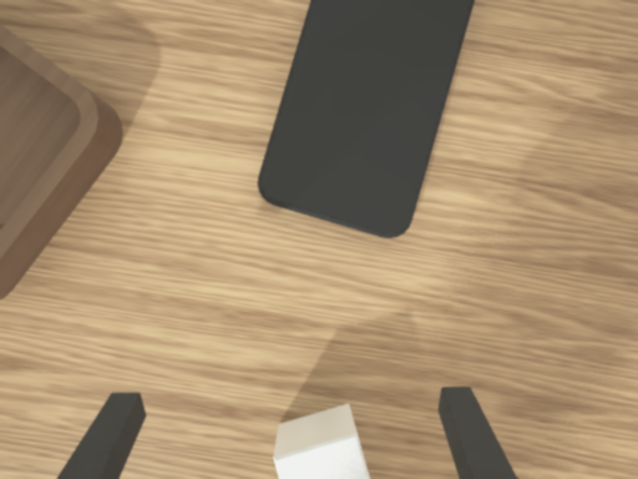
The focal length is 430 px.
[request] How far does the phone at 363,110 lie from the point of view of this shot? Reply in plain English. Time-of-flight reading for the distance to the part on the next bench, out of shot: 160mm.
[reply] The phone at 363,110 has a depth from the camera of 185mm.
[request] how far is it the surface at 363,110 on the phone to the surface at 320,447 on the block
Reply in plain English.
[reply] Taking depth into account, the surface at 363,110 on the phone and the surface at 320,447 on the block are 135mm apart.
